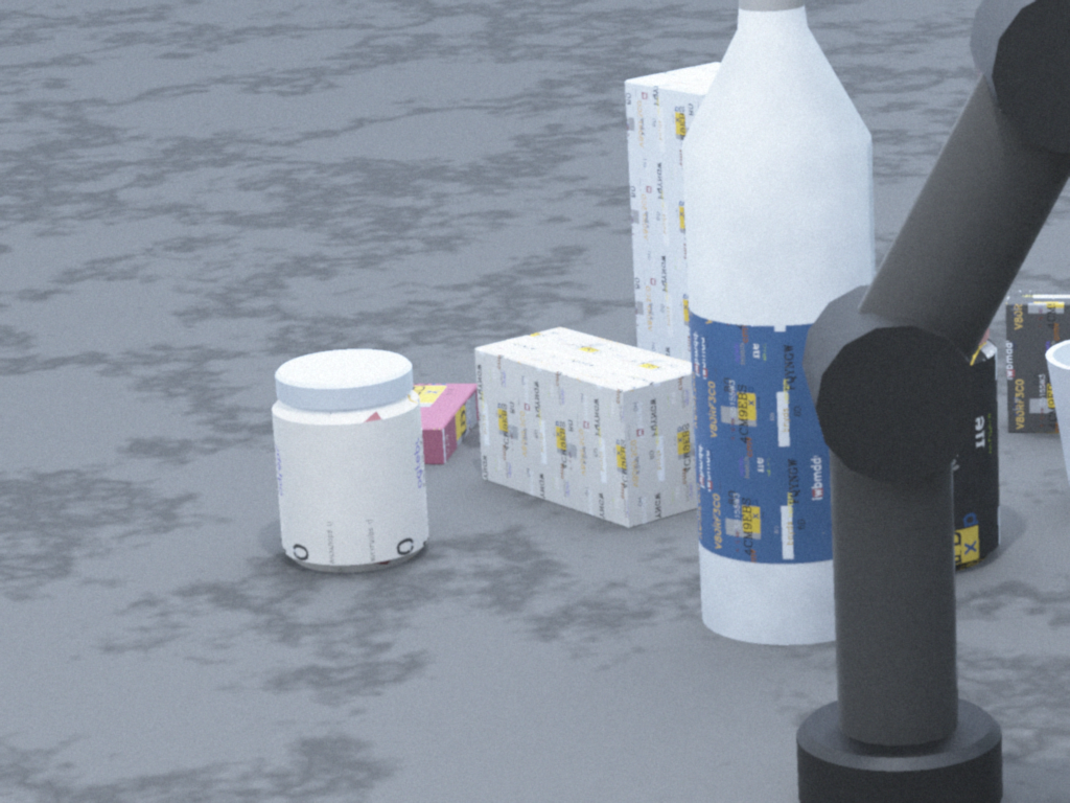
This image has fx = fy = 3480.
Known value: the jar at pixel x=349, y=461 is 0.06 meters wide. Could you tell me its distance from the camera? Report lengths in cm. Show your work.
Physical size ≈ 6.0 cm (from the question)
Edge pixels: (276, 466), (422, 455)
Size in pixels = √((422 − 276)² + (466 − 455)²) = 146 px
Depth = focal length × physical size ÷ size in pixels = 3480 × 6.0 ÷ 146 = 143.0 cm
